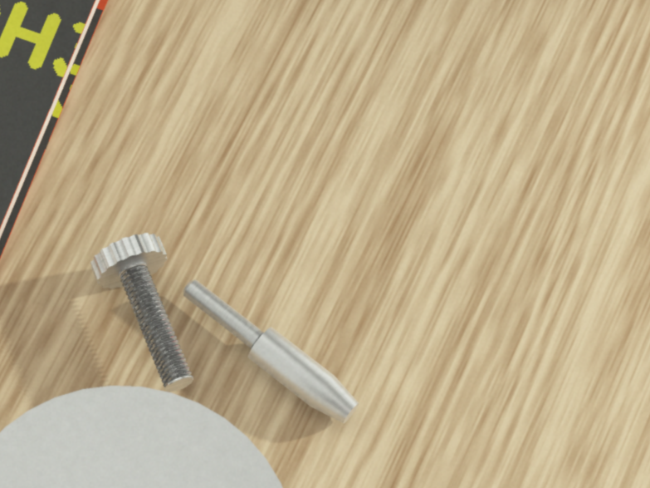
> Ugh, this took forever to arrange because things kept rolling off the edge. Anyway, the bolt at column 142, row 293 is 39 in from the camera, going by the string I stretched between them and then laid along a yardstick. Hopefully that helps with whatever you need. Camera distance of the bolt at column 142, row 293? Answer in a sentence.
The camera sees the bolt at column 142, row 293 at a depth of 39 in.
